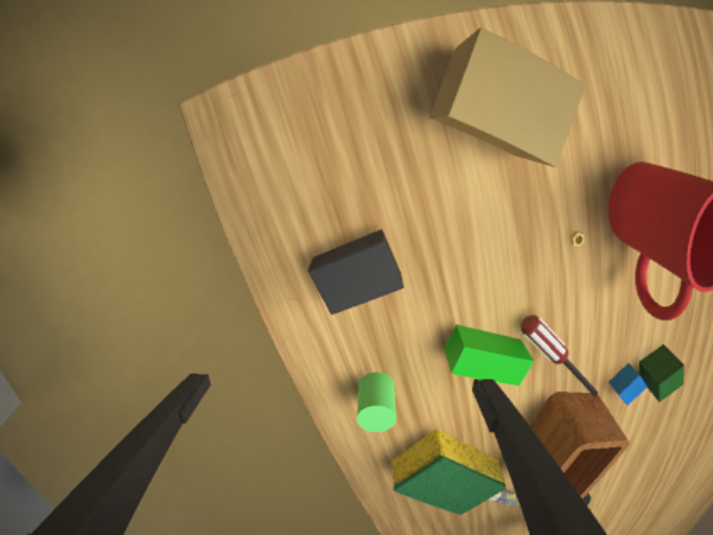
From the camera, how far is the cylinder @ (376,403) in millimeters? about 245 millimeters
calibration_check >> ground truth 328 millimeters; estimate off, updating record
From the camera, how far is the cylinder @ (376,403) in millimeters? 328 millimeters
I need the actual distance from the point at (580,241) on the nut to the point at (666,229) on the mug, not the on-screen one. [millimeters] about 98 millimeters
